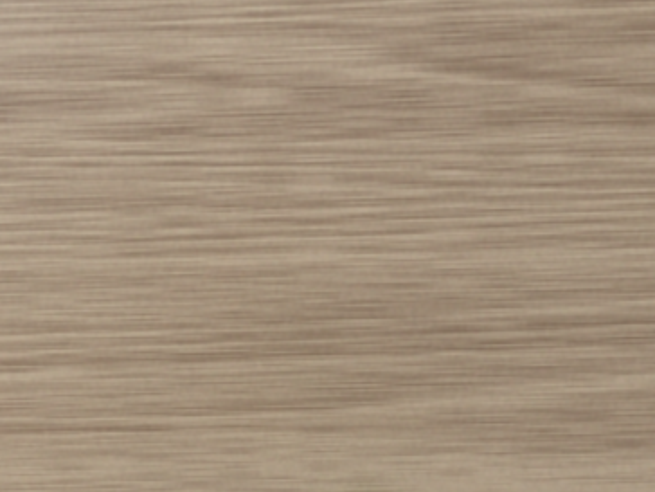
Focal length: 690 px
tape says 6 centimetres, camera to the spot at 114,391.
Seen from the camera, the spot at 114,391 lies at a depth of 6 centimetres.
